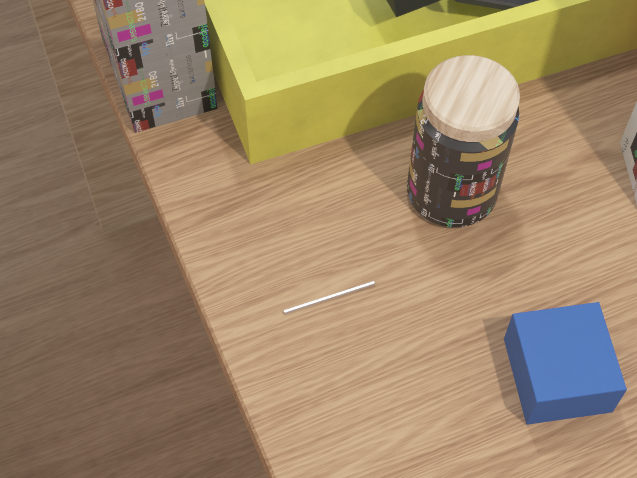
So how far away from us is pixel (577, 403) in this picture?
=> 674 millimeters
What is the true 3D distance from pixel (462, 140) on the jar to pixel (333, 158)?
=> 142 millimeters
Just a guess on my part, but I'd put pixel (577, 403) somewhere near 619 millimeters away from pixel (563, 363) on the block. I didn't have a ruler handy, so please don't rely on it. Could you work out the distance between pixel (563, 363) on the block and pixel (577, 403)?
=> 25 millimeters
